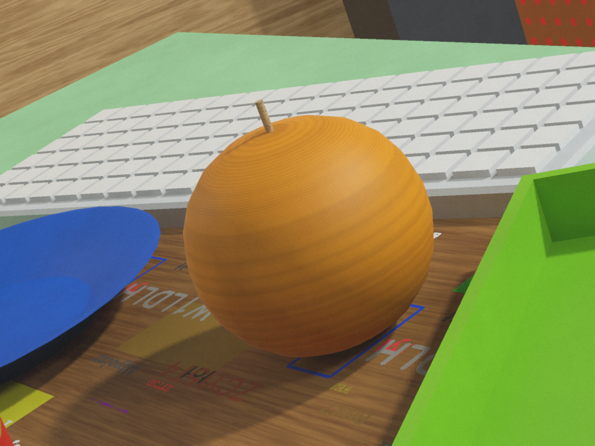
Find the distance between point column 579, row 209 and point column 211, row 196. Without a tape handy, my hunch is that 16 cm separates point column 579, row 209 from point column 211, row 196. 11.9 cm
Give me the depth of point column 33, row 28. 316.4 cm
